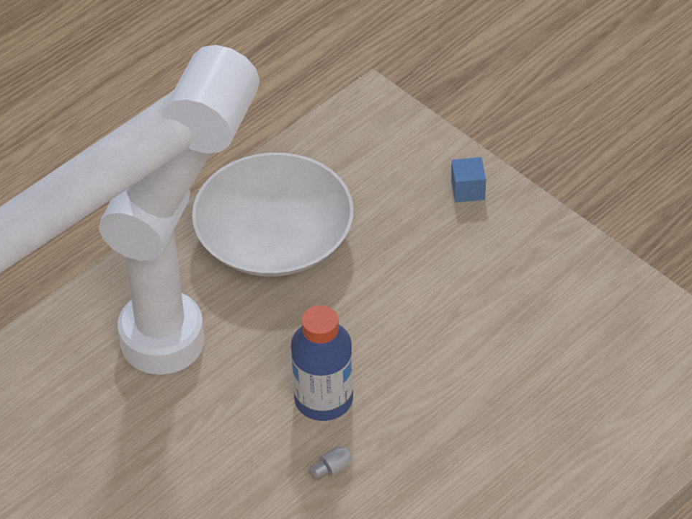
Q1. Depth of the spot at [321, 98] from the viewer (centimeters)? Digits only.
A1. 336

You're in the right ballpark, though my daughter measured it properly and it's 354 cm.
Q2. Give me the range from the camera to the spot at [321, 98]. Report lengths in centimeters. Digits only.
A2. 354

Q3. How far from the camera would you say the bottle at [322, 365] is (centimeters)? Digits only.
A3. 192

